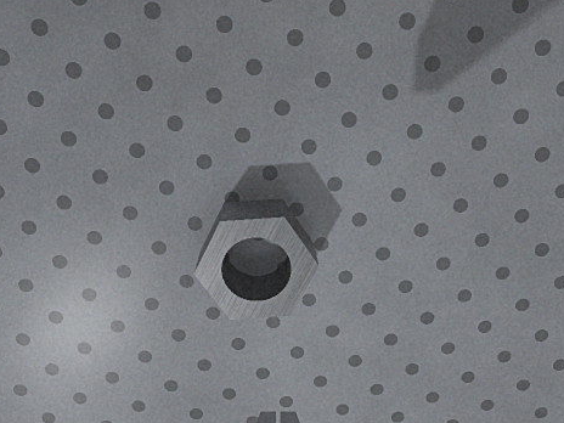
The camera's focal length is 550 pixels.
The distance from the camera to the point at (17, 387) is 23.3 cm.
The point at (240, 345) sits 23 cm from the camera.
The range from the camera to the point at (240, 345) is 23 cm.
